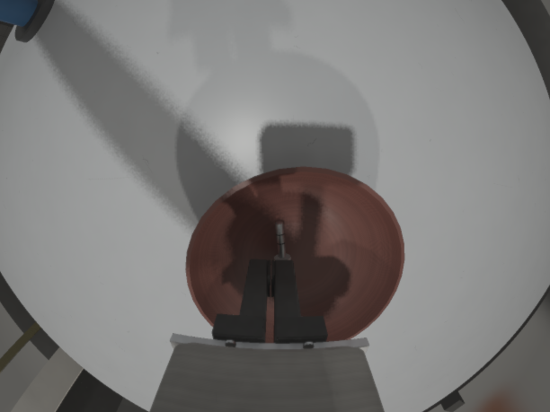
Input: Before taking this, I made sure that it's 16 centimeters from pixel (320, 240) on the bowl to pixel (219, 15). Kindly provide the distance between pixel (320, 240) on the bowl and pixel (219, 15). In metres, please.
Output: 0.16
